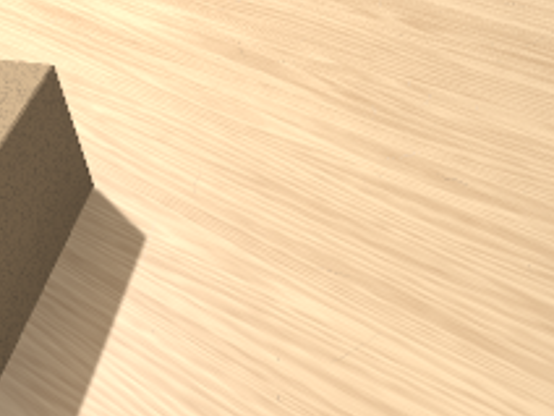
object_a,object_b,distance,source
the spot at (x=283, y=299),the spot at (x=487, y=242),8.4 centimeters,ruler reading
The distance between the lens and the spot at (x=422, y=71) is 29.2 centimeters.
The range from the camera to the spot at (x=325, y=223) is 22.3 centimeters.
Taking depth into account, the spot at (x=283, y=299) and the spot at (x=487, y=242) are 8.4 centimeters apart.
